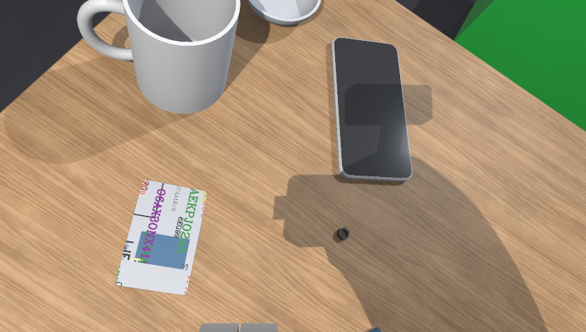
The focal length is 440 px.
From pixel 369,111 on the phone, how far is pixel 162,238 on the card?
Approx. 22.6 centimetres.
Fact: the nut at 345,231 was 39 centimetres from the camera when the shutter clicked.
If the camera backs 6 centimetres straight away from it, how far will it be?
45 centimetres.
